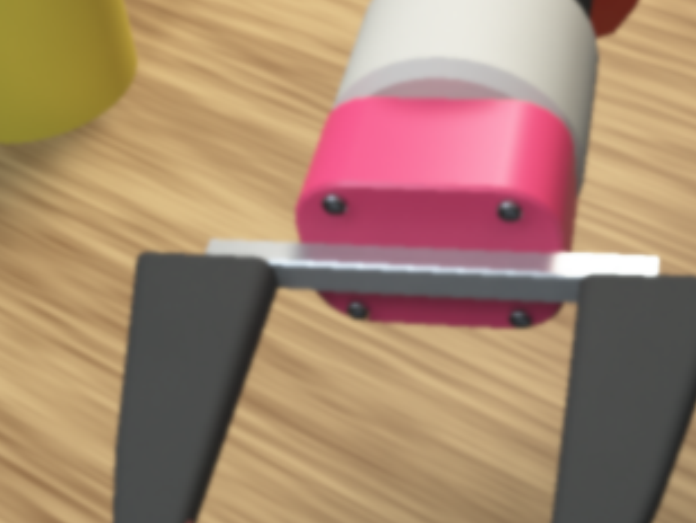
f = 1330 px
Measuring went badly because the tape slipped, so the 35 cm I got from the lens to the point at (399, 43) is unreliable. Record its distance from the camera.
Depth: 27.2 cm.
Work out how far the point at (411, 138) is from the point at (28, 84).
Around 32.5 cm, point to point.
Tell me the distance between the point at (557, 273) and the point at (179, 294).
Approximately 7.3 cm.
